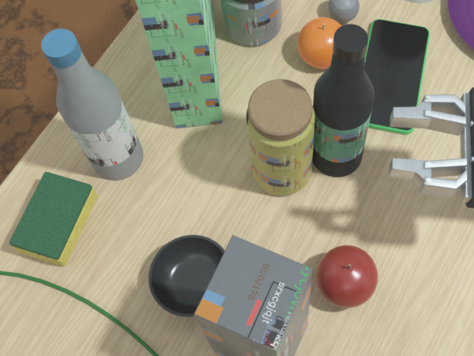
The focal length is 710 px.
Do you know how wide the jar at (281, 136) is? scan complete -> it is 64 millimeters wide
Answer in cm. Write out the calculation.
True size = 6.4 cm (given)
No estimate is needed, so the answer is 6.4 cm.
